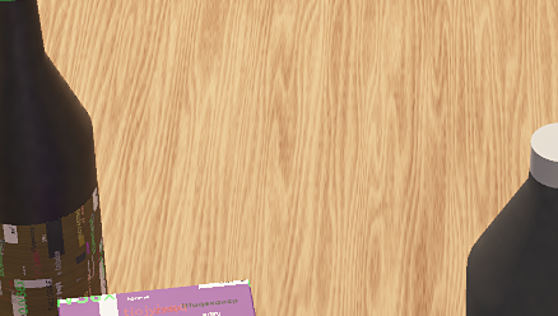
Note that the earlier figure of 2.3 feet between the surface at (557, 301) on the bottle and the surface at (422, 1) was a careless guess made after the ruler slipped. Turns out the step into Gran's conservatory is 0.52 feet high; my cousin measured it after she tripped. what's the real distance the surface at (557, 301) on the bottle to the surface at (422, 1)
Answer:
2.1 feet
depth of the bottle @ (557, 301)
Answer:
4.1 feet
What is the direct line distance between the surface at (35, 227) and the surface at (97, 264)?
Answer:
0.2 feet
